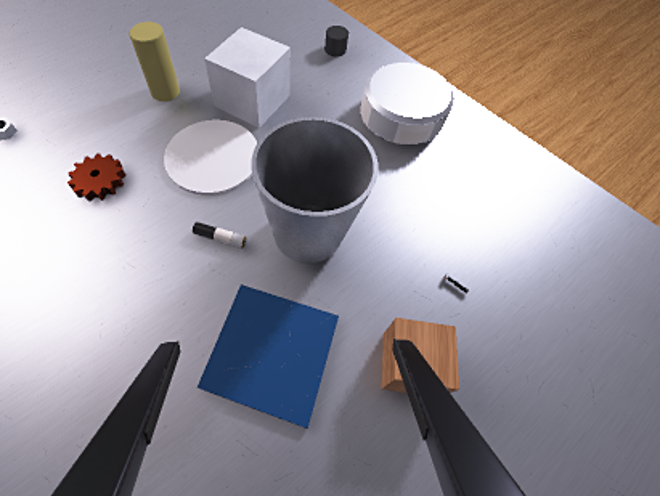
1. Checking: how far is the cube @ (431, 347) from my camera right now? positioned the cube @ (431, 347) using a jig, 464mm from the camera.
464mm
